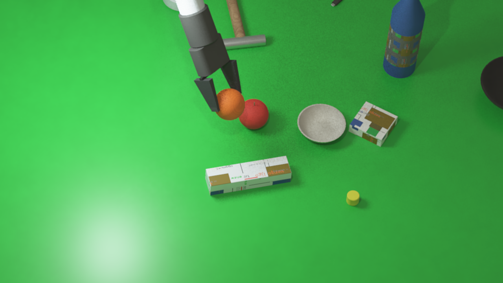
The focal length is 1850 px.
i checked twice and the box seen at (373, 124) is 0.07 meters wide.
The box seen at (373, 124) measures 0.07 meters across.
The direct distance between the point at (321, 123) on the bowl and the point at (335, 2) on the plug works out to 0.3 meters.
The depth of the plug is 3.59 meters.
